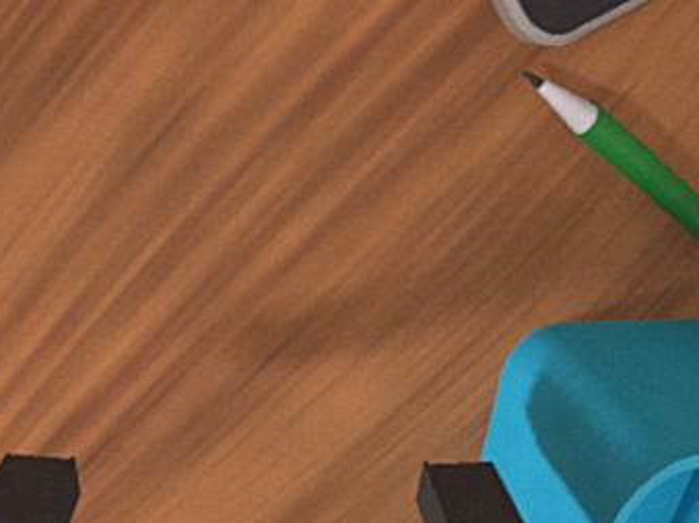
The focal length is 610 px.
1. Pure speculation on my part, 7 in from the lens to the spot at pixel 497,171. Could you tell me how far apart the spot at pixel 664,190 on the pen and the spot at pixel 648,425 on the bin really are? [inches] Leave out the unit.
2
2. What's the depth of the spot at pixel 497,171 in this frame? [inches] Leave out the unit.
5
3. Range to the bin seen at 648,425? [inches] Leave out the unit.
4
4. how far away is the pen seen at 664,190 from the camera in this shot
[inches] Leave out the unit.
5
